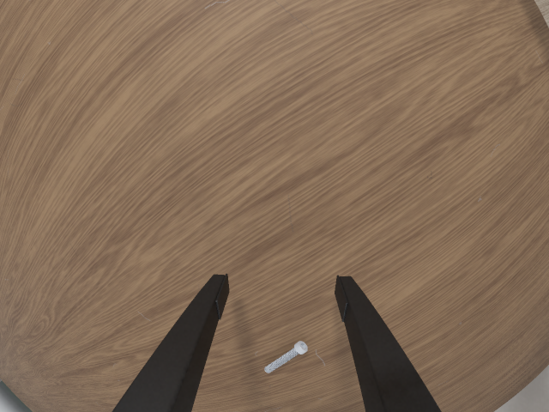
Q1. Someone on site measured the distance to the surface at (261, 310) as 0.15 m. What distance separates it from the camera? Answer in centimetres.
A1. 15cm.

